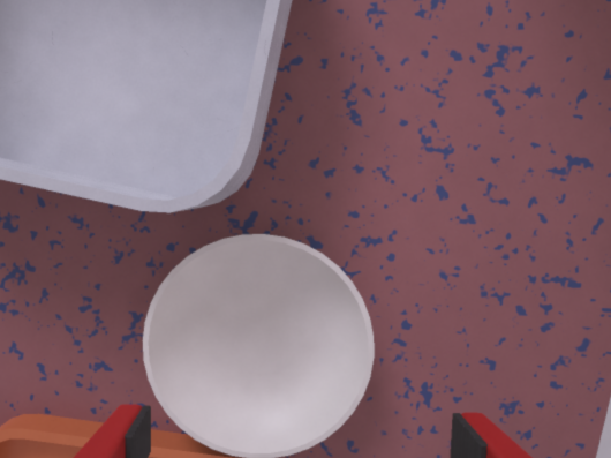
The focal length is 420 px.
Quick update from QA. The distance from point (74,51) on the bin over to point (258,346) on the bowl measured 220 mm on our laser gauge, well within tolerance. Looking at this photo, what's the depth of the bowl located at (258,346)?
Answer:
270 mm
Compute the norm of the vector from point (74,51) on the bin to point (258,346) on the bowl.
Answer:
220 mm
